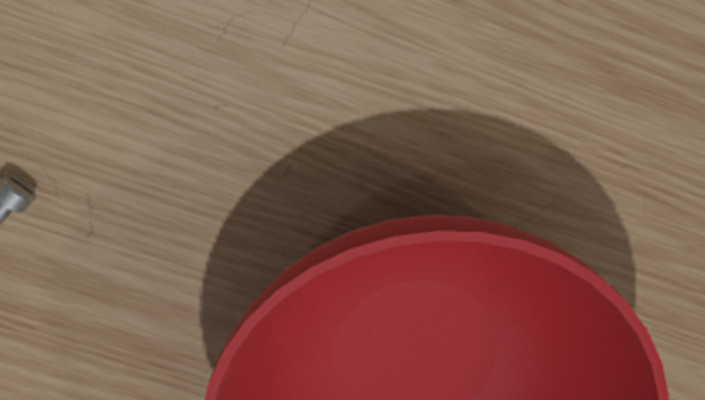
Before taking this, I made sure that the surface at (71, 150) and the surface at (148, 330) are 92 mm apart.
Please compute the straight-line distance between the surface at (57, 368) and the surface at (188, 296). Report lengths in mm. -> I get 70 mm.
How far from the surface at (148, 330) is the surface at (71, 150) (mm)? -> From what you told me, 92 mm.
